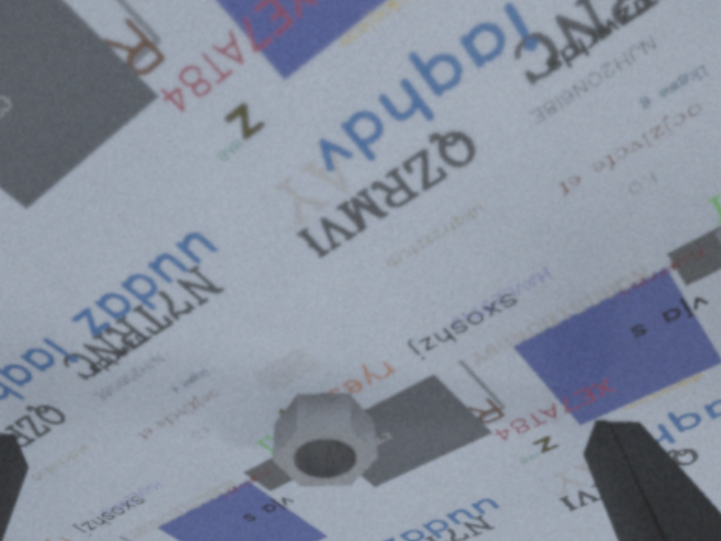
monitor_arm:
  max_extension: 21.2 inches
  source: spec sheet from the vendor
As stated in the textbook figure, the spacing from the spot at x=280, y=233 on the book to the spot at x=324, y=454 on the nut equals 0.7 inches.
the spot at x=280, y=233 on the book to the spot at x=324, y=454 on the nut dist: 0.7 inches.
